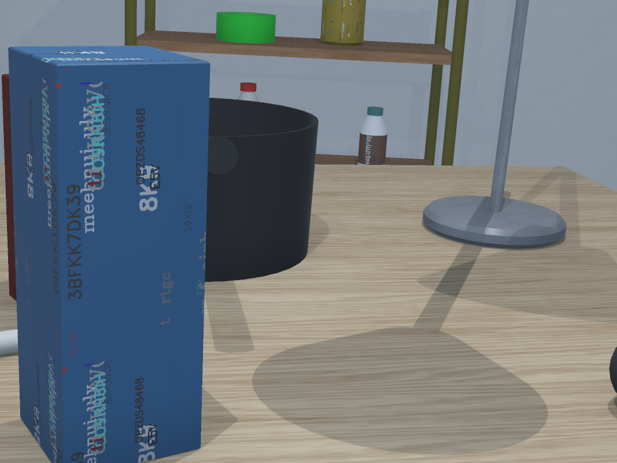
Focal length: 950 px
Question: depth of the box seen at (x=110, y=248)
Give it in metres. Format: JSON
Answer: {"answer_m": 0.433}

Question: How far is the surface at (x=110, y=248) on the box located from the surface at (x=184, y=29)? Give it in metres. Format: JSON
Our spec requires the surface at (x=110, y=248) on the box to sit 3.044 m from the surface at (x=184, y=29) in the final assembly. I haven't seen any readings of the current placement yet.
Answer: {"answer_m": 2.849}

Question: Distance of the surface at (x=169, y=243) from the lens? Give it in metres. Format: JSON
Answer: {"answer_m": 0.449}

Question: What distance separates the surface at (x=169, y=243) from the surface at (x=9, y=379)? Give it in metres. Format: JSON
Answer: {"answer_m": 0.173}

